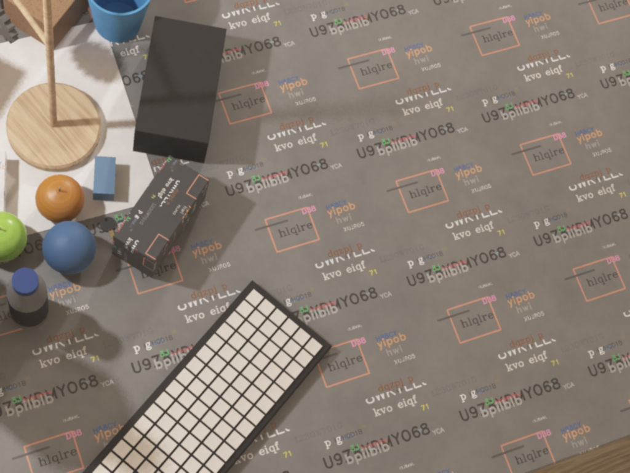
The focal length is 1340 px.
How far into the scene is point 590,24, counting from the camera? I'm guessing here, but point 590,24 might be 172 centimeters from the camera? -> The camera depth at point 590,24 is 190 centimeters.
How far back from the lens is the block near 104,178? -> The block near 104,178 sits 168 centimeters from the camera.
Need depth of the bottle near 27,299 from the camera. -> The camera is separated from the bottle near 27,299 by 153 centimeters.
